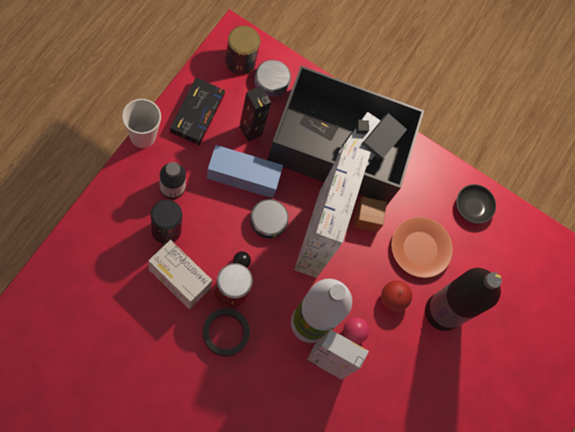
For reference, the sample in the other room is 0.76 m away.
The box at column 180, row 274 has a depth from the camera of 1.77 m.
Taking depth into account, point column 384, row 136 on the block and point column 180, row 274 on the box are 0.55 m apart.
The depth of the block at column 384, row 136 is 1.89 m.
